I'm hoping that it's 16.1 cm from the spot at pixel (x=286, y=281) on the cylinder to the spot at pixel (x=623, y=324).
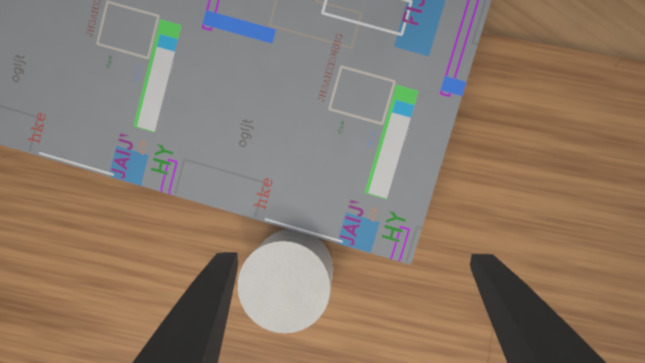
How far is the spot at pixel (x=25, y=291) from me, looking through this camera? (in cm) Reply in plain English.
The z-distance from the camera to the spot at pixel (x=25, y=291) is 21.3 cm.

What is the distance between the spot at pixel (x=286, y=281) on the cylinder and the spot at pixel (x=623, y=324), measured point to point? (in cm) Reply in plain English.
Straight-line distance, the spot at pixel (x=286, y=281) on the cylinder to the spot at pixel (x=623, y=324): 14.3 cm.

